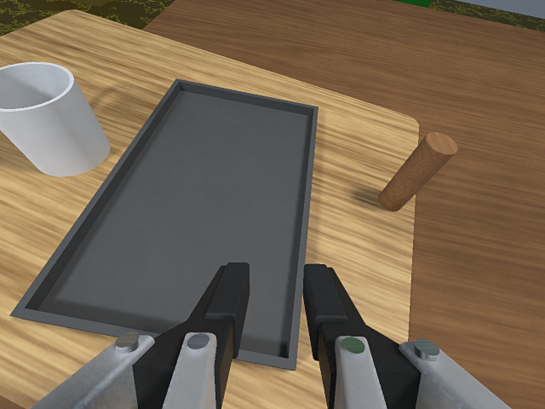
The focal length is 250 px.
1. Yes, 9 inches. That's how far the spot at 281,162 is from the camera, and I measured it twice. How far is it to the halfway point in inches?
4.5 inches.
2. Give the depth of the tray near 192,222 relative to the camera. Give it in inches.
7.3 inches.
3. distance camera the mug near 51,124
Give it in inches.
6.4 inches.
